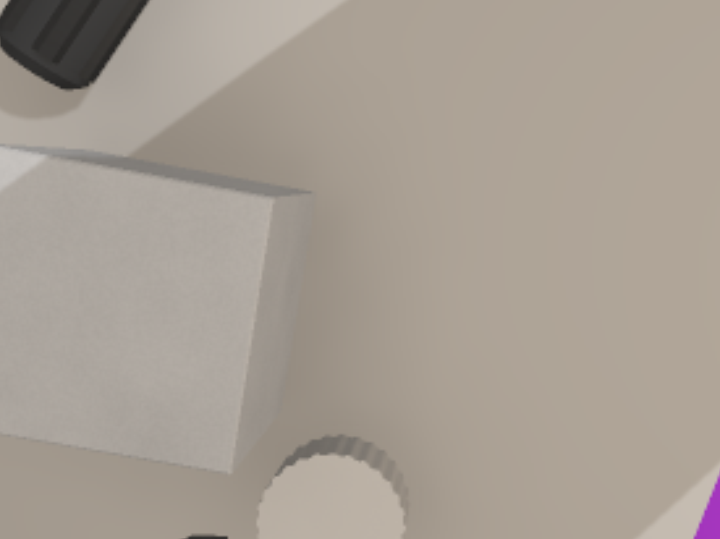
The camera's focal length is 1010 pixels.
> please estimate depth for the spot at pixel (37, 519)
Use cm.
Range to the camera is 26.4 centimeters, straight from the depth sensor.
Using the given value, 26.4 centimeters.
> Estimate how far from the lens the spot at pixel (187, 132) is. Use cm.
The camera is 25.1 centimeters from the spot at pixel (187, 132).
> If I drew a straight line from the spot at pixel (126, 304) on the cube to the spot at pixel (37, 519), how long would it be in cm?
9.4 centimeters
